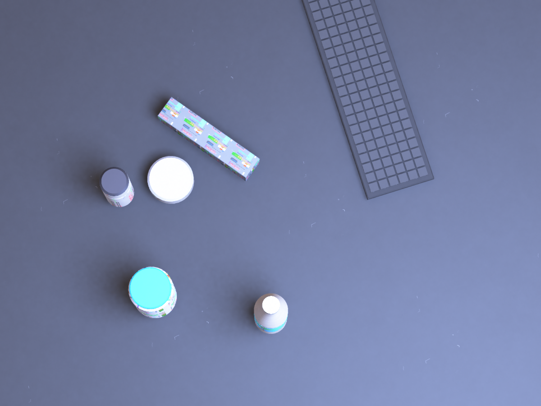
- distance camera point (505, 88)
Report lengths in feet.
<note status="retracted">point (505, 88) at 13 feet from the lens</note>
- 11 feet
